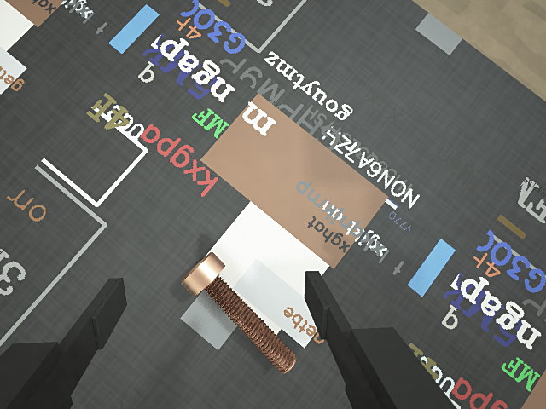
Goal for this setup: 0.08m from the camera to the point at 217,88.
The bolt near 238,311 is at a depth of 0.24m.
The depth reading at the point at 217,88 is 0.29m.
